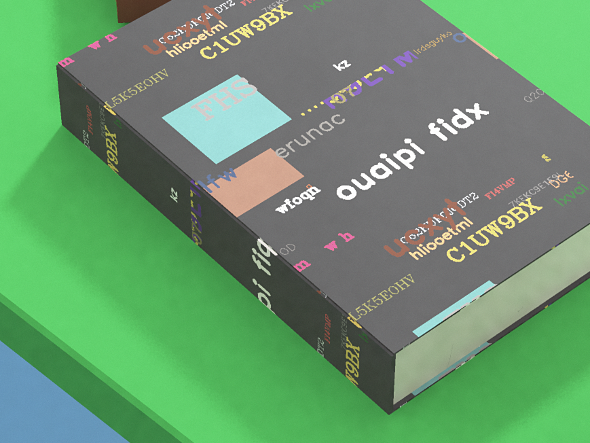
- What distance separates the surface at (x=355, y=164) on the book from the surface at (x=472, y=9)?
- 14.5 centimeters.
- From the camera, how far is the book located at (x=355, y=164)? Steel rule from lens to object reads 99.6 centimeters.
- 99.6 centimeters.
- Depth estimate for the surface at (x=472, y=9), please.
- 112.1 centimeters.
